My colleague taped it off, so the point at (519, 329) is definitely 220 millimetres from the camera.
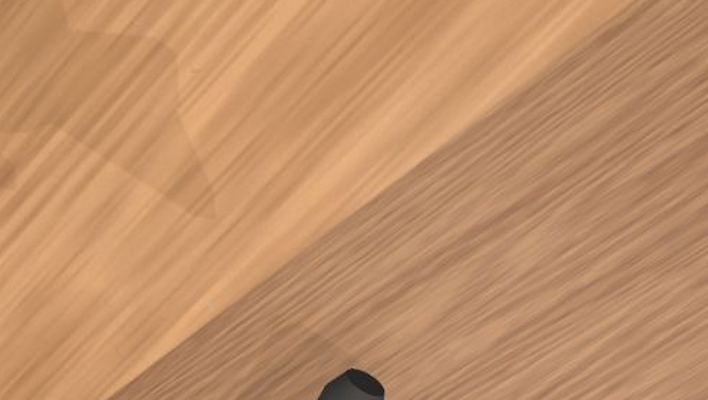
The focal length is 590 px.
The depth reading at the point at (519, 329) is 220 millimetres.
